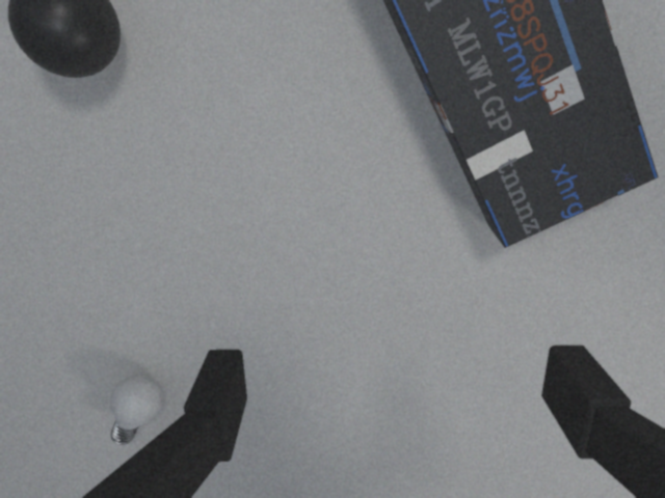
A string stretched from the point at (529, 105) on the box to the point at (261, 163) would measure 5 in.
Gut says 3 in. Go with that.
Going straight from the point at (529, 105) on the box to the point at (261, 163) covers 5 in.
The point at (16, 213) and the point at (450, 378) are 10 in apart.
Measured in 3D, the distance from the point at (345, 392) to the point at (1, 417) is 9 in.
